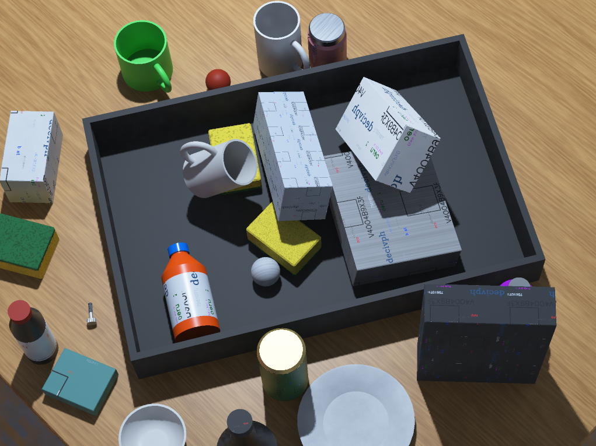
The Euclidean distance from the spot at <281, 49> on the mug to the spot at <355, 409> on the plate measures 0.57 m.
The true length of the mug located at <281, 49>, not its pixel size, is 0.11 m.
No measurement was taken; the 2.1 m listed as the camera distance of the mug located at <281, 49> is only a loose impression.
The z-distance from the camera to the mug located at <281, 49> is 2.02 m.
